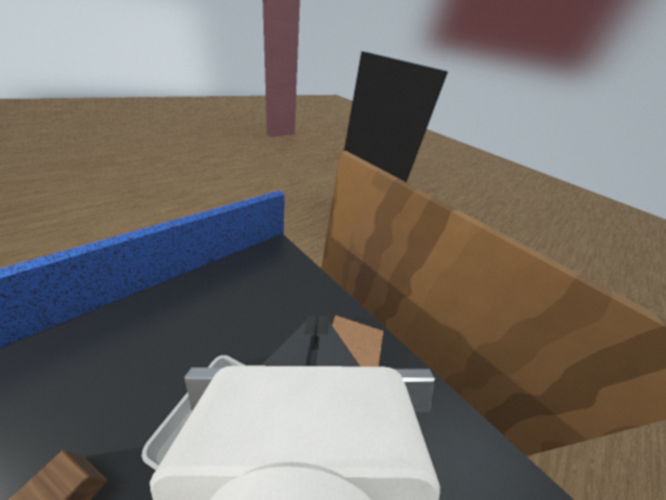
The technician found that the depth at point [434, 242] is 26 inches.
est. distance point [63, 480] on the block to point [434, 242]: 30.2 inches
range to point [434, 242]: 26 inches
